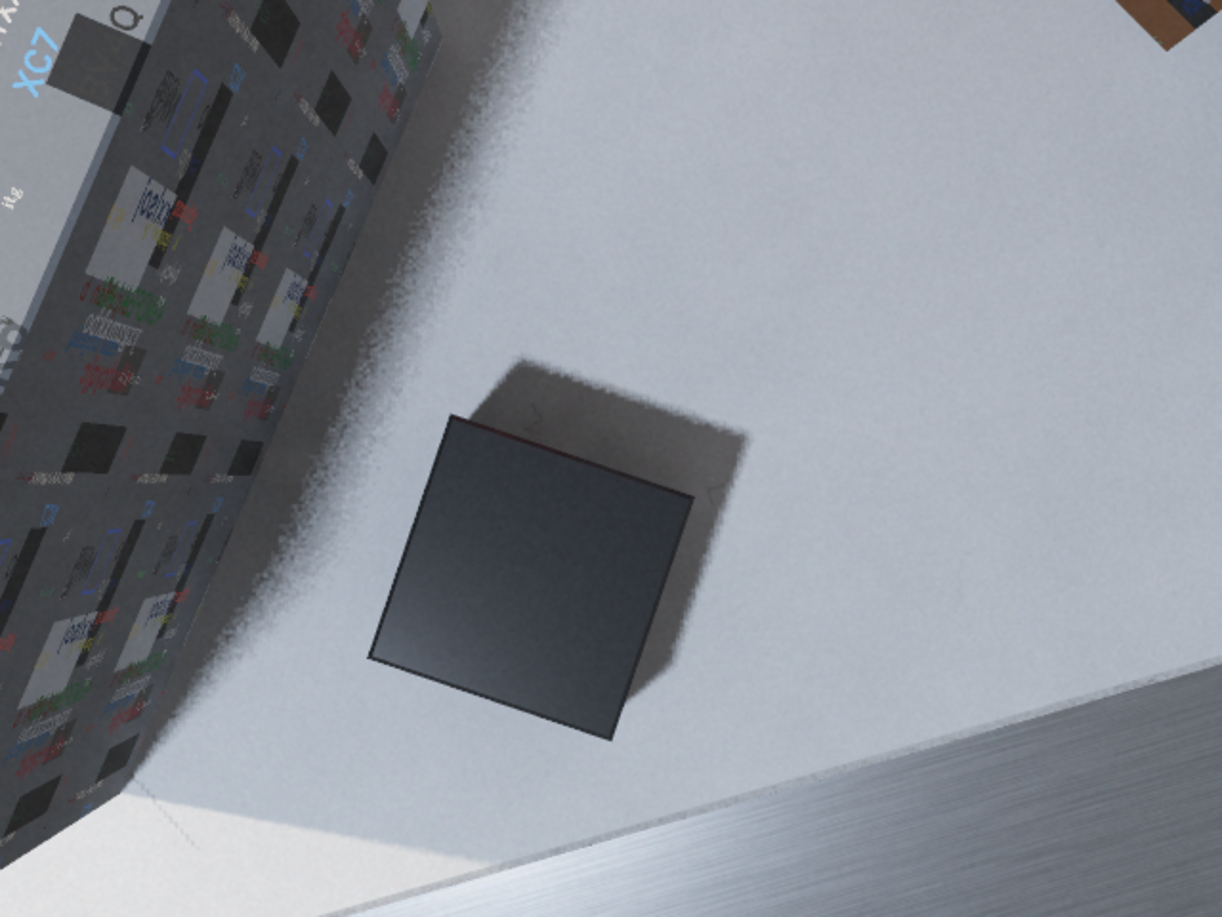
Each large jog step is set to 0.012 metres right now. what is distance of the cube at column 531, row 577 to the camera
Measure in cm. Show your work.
True size ~ 4.4 cm
Edge pixels: (410, 536), (652, 619)
Size in the image = sqrt((652 - 410)**2 + (619 - 536)**2) = 256 px
Focal length ~ 2220 px
Depth = focal length * true size / size in the image = 2220 * 4.4 / 256 = 38.2 cm
